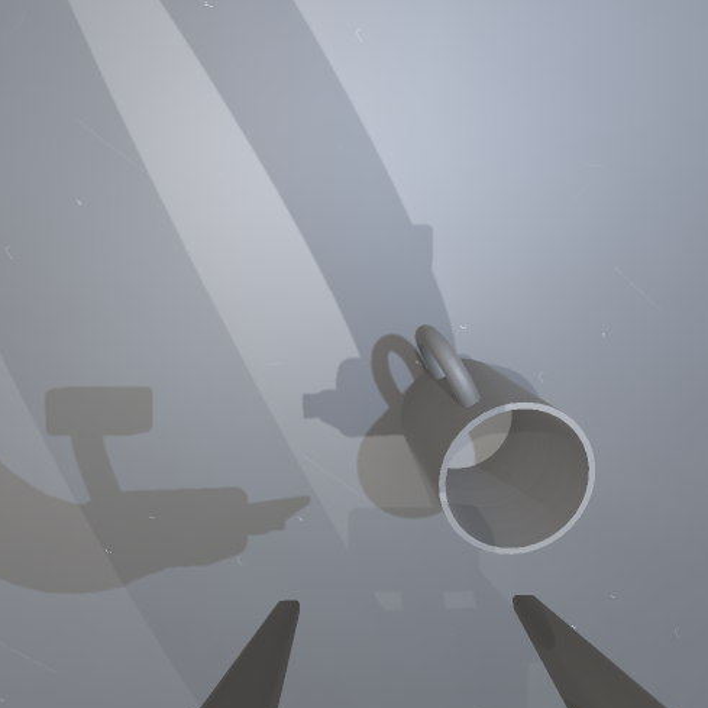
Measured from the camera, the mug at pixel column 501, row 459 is 34.6 cm away.
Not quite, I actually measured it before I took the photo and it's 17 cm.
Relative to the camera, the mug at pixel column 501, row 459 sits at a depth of 17 cm.
